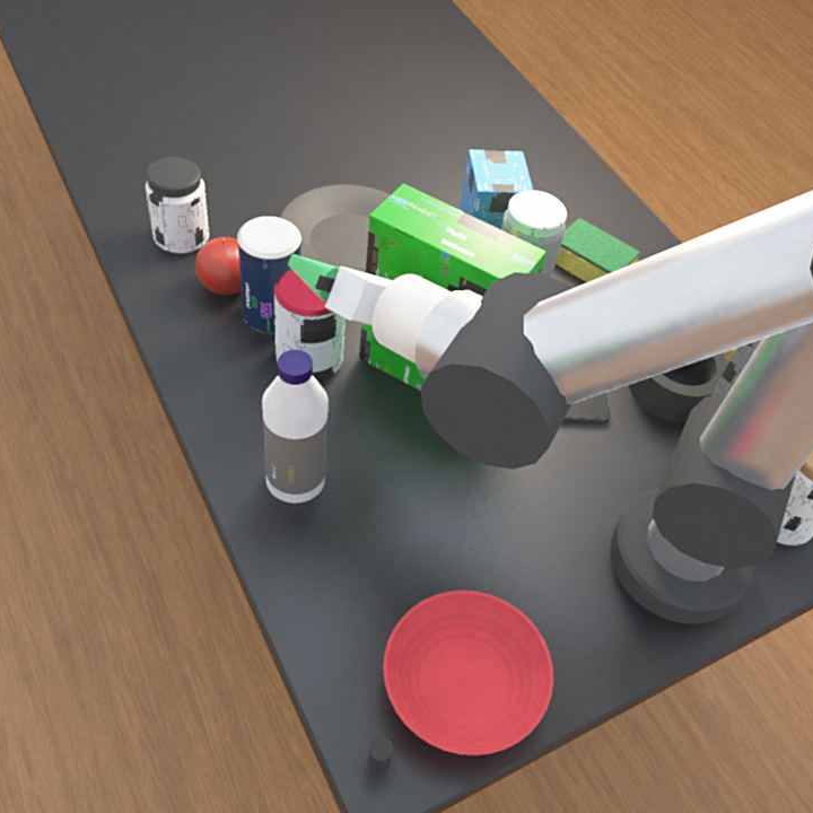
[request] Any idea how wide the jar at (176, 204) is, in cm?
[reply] 6
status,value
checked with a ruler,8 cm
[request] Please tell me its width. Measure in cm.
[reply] 8
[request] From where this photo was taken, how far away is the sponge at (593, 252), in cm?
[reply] 147
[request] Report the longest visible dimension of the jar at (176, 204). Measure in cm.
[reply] 14
